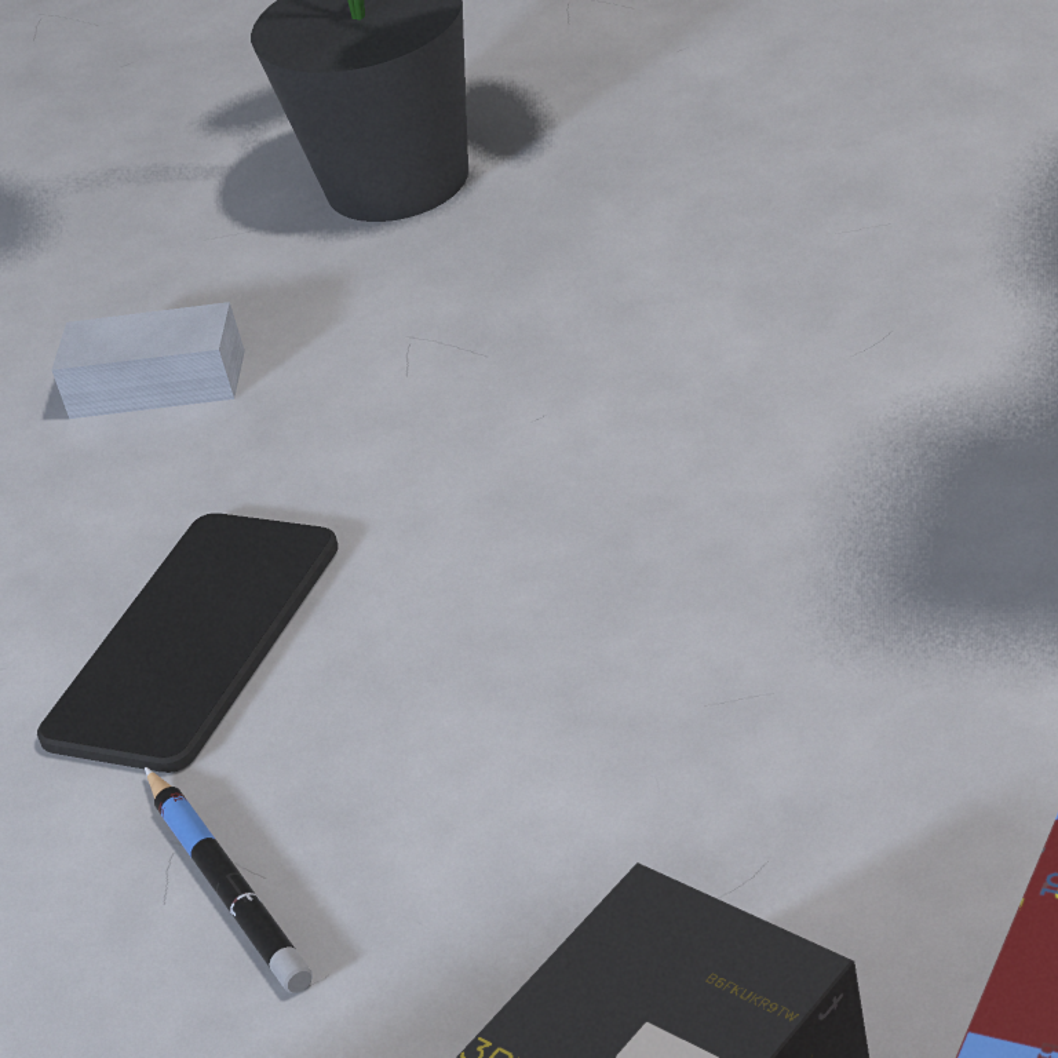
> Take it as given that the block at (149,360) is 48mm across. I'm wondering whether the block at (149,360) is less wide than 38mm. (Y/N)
N.
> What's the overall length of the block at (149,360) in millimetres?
90
